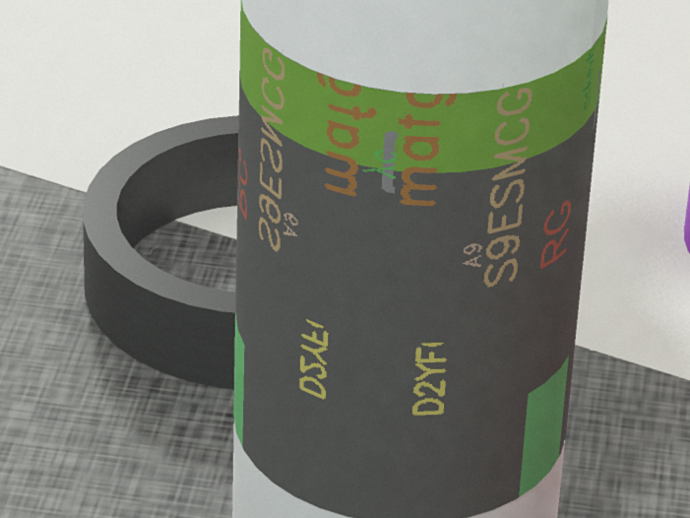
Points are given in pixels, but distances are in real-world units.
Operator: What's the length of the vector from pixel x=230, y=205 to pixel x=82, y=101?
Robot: Approximately 7 cm.
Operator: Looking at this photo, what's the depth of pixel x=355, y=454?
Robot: Roughly 61.7 cm.
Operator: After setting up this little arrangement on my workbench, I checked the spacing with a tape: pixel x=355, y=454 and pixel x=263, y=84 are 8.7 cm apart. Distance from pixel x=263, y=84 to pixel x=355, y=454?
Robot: Based on your figure, 8.7 cm.
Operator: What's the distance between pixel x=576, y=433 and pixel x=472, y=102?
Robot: Straight line: 17.5 cm.
